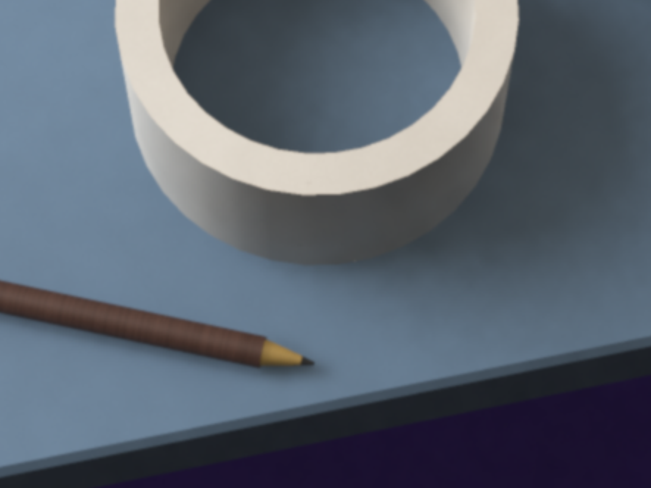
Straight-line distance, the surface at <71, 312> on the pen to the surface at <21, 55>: 0.075 m.
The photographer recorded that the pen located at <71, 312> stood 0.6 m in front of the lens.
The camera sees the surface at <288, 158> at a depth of 0.571 m.
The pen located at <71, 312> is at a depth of 0.6 m.
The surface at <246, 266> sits 0.612 m from the camera.
